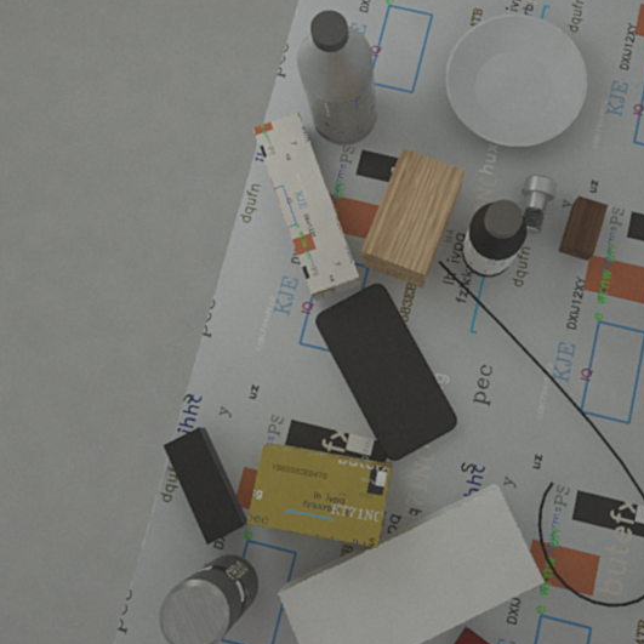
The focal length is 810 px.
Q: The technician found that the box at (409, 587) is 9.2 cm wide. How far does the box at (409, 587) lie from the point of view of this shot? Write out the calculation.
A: Actual span = 9.2 cm, as given
Edge pixels: (383, 536), (431, 637)
Span in pixels = sqrt((431 - 383)^2 + (637 - 536)^2) = 112 px
Depth = focal length * actual span / span in pixels = 810 * 9.2 / 112 = 66.5 cm
